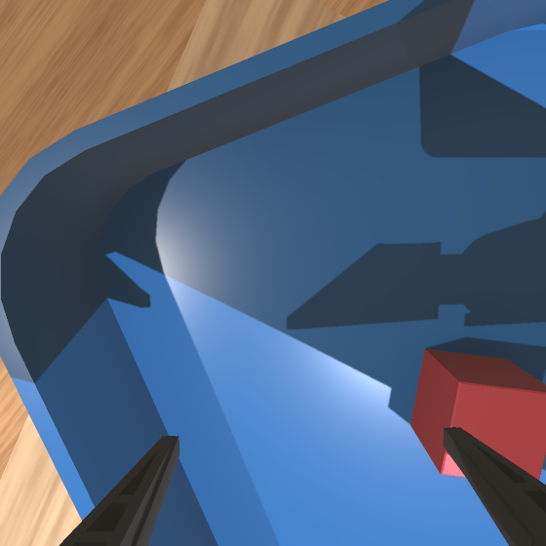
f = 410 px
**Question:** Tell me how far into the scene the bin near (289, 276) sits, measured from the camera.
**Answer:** 0.187 meters.

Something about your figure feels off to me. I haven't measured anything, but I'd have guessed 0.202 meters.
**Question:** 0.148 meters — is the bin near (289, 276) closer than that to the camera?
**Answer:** No.

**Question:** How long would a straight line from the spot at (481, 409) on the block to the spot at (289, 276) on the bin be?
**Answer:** 0.092 meters.

